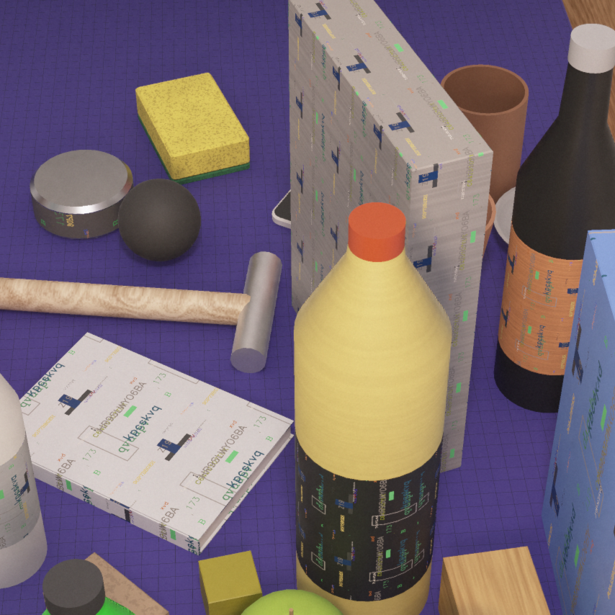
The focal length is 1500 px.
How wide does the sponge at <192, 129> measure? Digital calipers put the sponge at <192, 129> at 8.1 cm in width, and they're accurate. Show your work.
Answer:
Real span ~ 8.1 cm (from the question)
There's nothing to calculate: the width is 8.1 cm.
